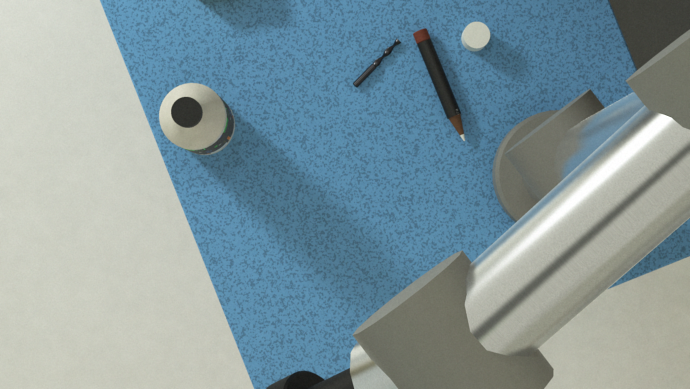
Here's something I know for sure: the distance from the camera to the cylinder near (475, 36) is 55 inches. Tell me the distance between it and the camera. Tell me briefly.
Using the given value, 55 inches.

